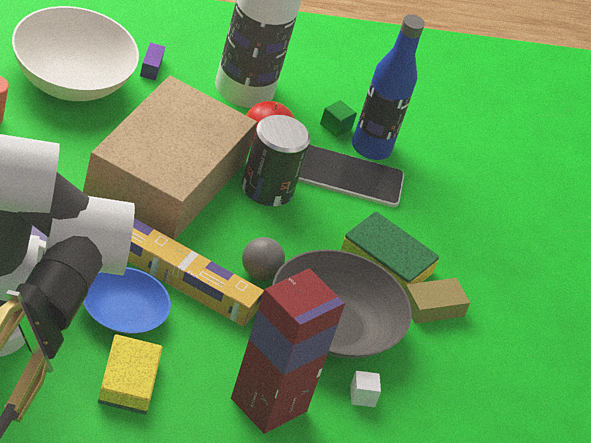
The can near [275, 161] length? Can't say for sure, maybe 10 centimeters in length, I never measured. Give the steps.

Distance ≈ 278.0 cm
Opposite edges: (262, 204), (288, 116)
Apparent size = √((288 − 262)² + (204 − 116)²) = 92 px
Focal length ≈ 2050 px
Physical size = distance × apparent size ÷ focal length = 278.0 × 92 ÷ 2050 = 12.5 cm
